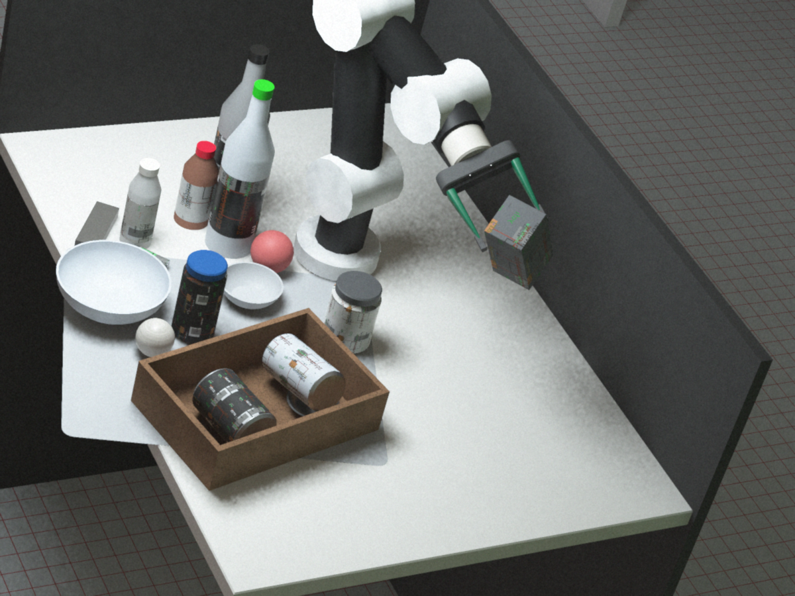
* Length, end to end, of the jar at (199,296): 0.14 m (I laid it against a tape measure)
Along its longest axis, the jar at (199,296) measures 0.14 m.
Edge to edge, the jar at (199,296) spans 0.06 m.
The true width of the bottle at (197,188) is 0.05 m.
